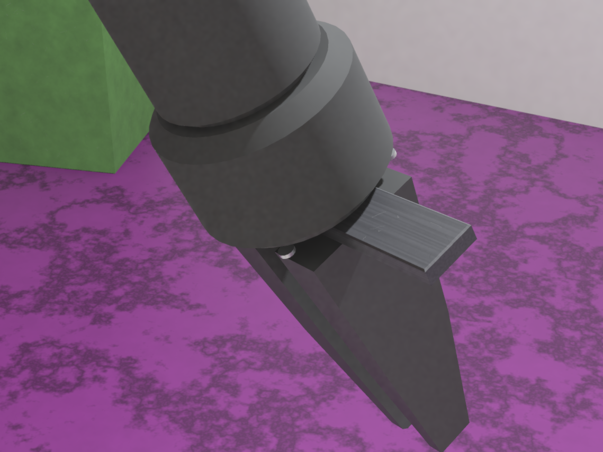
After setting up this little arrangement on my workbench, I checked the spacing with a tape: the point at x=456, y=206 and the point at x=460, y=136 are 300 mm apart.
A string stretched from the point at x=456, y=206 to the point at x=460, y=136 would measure 300 mm.
